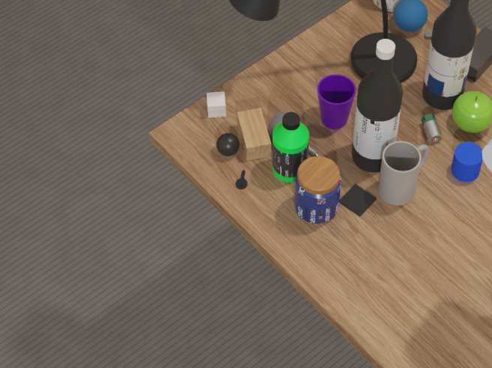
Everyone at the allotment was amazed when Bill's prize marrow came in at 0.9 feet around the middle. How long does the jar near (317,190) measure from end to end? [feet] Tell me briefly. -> Probably 0.4 feet.
